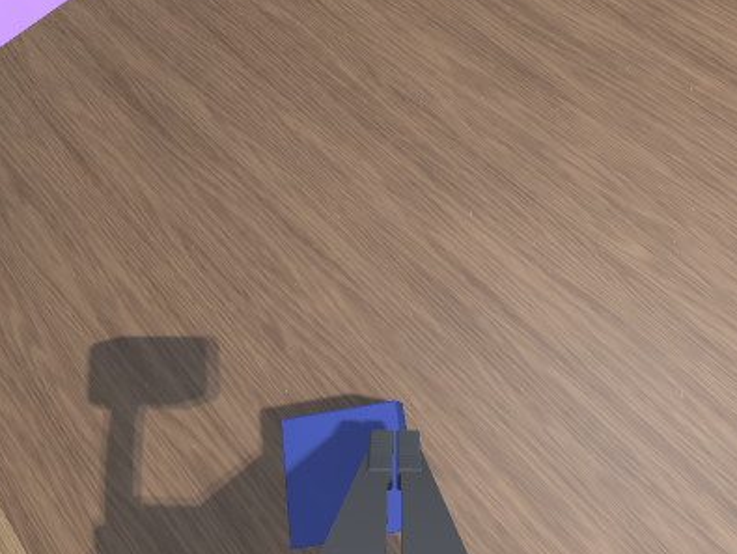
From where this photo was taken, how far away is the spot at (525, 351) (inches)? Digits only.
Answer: 8.5
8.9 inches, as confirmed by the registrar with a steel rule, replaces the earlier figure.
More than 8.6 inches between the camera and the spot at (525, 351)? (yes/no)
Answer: yes
